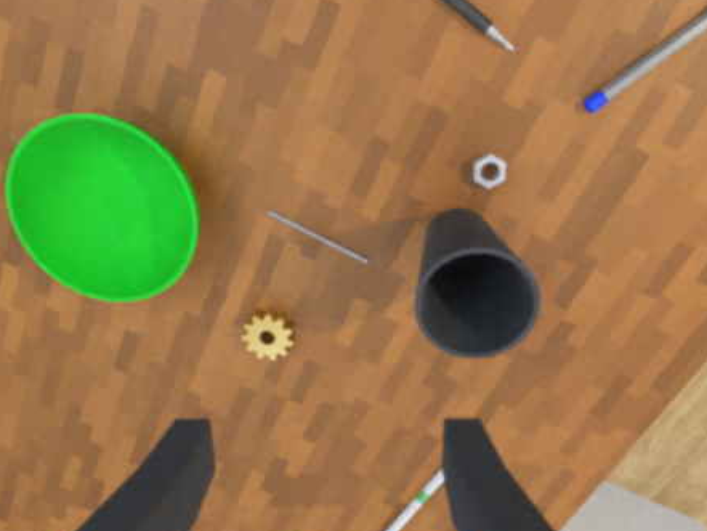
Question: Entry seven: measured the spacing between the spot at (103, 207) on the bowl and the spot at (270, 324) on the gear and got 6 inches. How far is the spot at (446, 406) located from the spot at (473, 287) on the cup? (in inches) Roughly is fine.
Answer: Straight-line distance, the spot at (473, 287) on the cup to the spot at (446, 406): 5 inches.

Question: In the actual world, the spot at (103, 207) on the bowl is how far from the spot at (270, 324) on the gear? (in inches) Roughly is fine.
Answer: The segment joining the spot at (103, 207) on the bowl and the spot at (270, 324) on the gear has a length of 6 inches.

